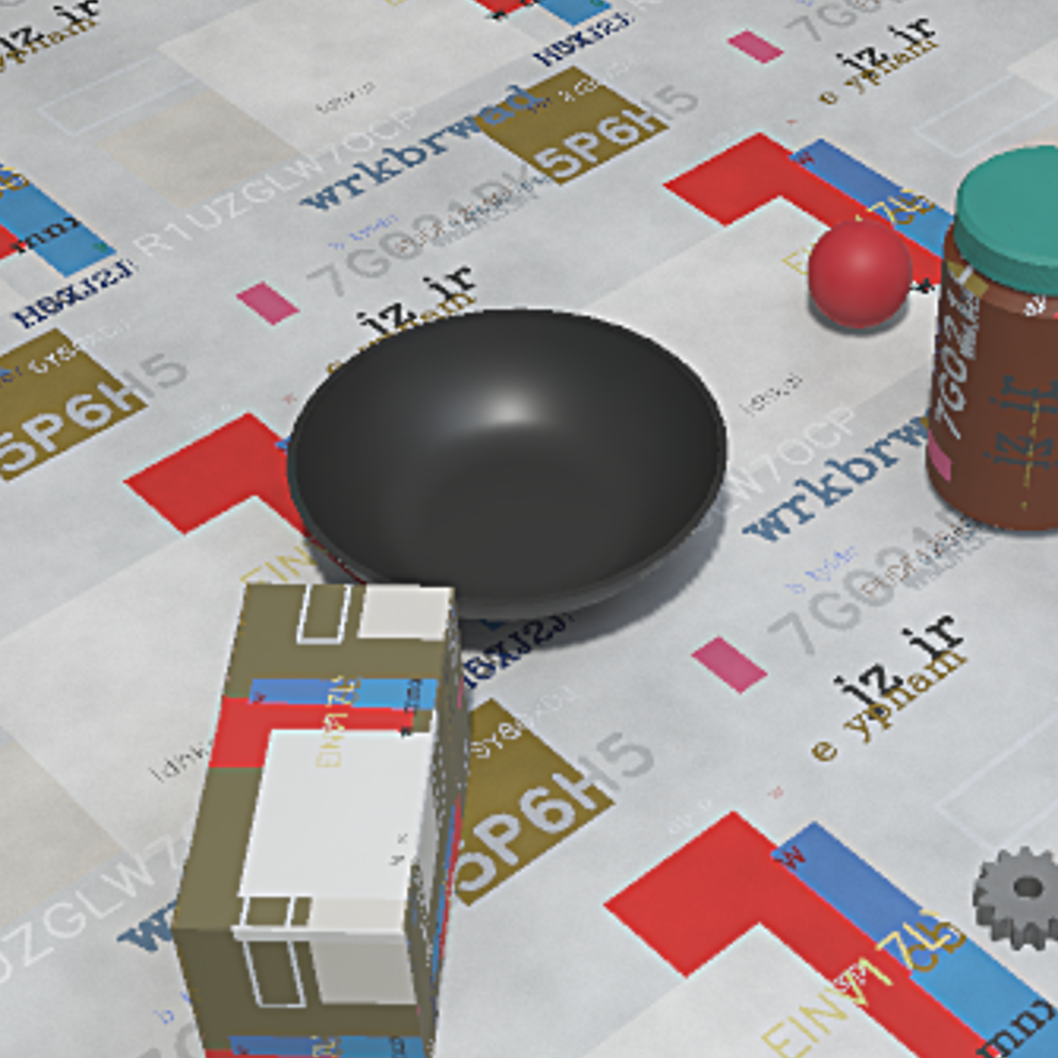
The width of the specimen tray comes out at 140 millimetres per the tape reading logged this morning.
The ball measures 38 millimetres across.
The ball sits 890 millimetres from the camera.
